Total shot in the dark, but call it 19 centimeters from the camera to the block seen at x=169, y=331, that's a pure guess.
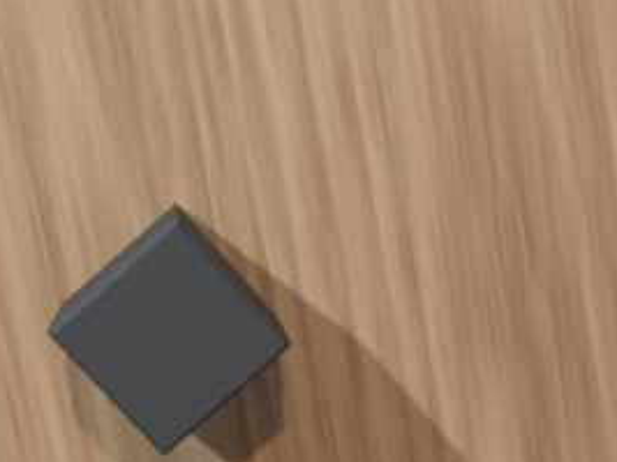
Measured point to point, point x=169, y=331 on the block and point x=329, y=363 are 4.9 centimeters apart.
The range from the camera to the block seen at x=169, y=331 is 20.4 centimeters.
